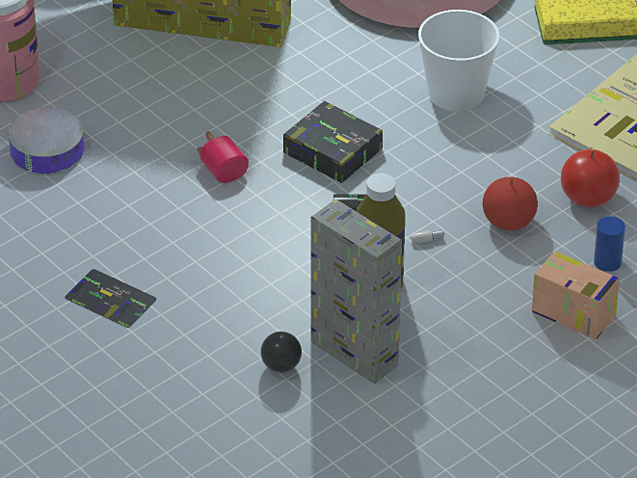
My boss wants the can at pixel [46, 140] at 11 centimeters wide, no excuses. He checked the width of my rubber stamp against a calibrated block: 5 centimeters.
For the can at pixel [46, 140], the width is 8 centimeters.
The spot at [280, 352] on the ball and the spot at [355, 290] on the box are 11 centimeters apart.
